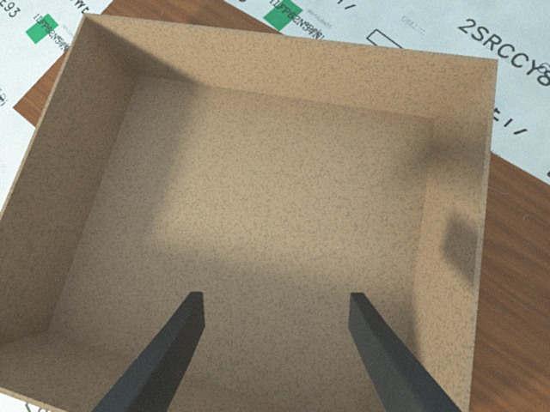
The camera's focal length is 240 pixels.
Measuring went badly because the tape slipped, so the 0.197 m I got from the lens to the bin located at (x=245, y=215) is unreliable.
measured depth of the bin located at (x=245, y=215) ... 0.224 m
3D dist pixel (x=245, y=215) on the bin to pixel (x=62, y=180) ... 0.159 m
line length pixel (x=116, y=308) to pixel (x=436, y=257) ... 0.272 m
